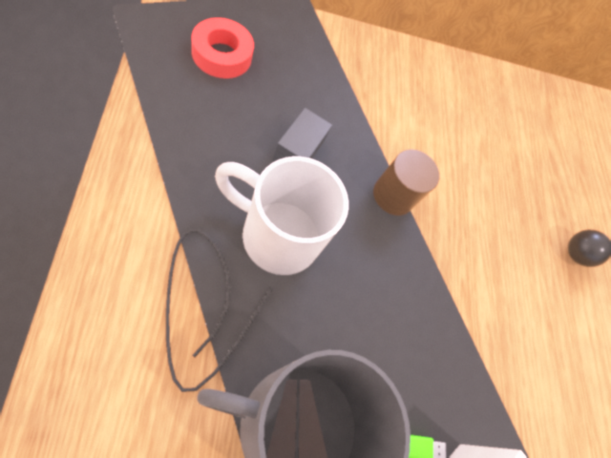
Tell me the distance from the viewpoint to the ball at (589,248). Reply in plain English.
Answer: 43.8 centimetres from the camera.
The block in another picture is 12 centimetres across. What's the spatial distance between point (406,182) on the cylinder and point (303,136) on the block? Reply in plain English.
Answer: Roughly 10.4 centimetres in a straight line.
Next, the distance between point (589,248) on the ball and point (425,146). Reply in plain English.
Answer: It comes to 19.4 centimetres.
